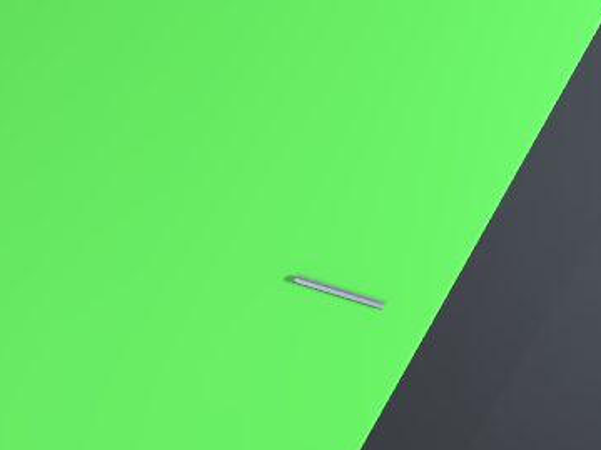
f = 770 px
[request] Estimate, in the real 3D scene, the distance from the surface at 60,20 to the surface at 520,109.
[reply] 21.5 cm
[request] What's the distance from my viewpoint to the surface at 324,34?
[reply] 35.6 cm
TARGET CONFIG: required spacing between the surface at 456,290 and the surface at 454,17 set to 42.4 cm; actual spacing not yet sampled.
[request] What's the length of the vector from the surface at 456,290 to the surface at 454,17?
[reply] 72 cm
